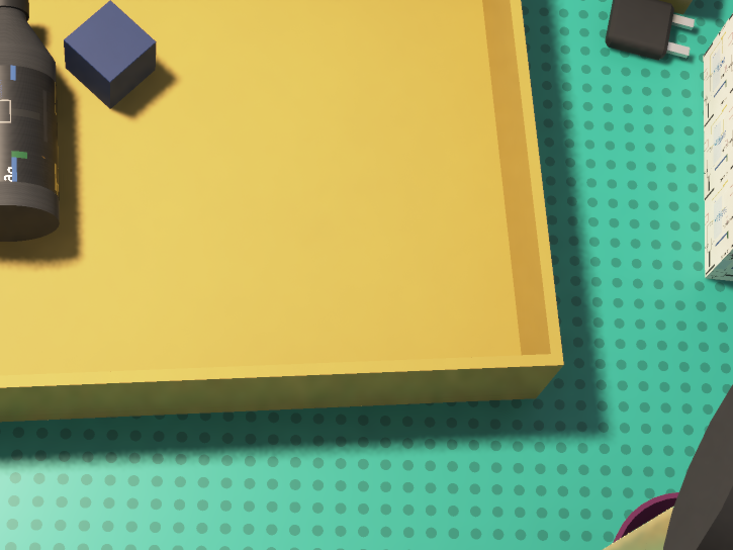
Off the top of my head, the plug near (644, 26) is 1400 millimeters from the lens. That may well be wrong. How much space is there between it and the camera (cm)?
The distance between the lens and the plug near (644, 26) is 118.3 cm.

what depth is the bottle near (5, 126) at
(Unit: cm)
In camera coordinates, the bottle near (5, 126) has a depth of 104.7 cm.

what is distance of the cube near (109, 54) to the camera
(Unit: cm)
The camera sees the cube near (109, 54) at a depth of 109.5 cm.

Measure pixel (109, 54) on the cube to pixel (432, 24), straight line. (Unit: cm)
Going straight from pixel (109, 54) on the cube to pixel (432, 24) covers 22.1 cm.

